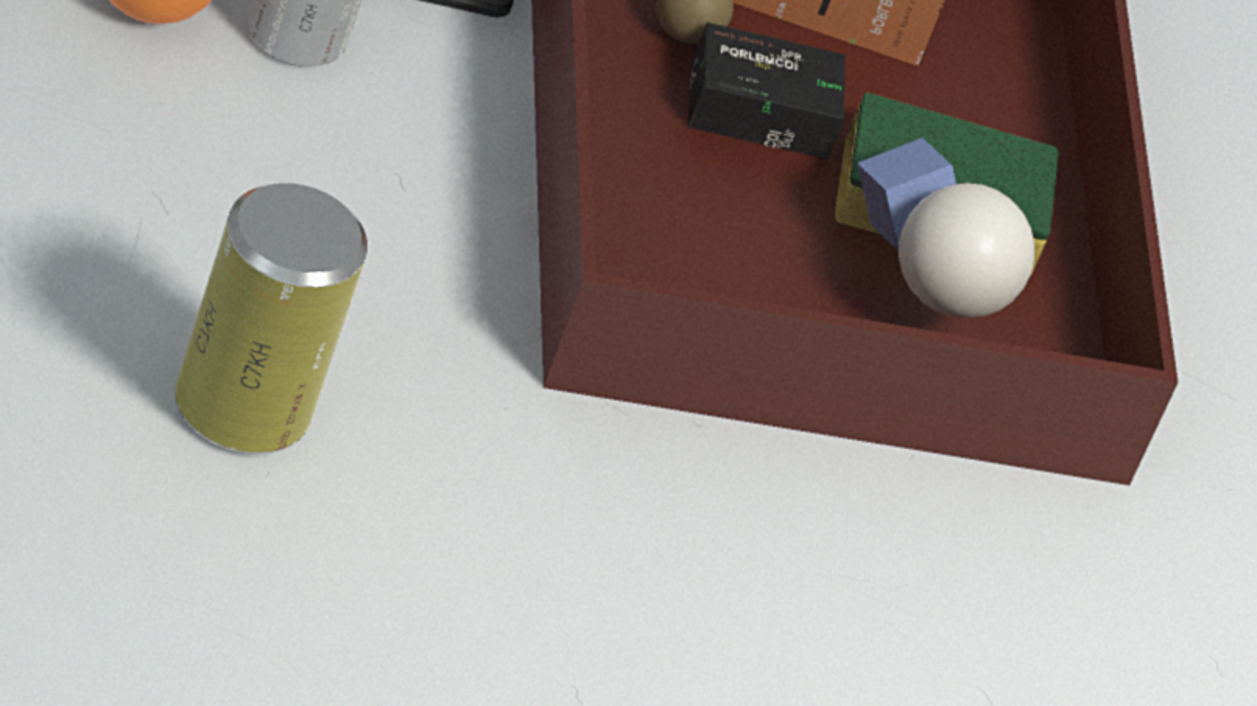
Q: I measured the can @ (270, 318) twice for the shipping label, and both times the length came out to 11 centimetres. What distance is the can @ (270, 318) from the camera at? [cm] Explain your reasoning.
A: Real size = 11.0 cm, as given
Edges: (226, 448), (313, 188)
Size in pixels = sqrt((313 - 226)**2 + (448 - 188)**2) = 274 px
Focal length ~ 6050 px
Distance = focal length * real size / size in pixels = 6050 * 11.0 / 274 = 242.9 cm
